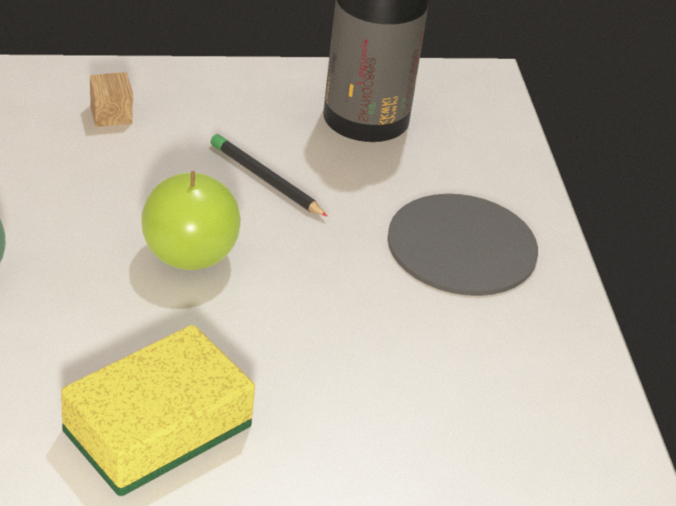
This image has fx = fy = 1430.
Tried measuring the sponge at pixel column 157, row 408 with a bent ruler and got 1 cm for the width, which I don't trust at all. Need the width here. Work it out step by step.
Distance ≈ 76.0 cm
Edges: (130, 355), (187, 460)
Apparent size = √((187 - 130)² + (460 - 355)²) = 119 px
Real size = distance · apparent size / focal length = 76.0 · 119 / 1430 = 6.3 cm
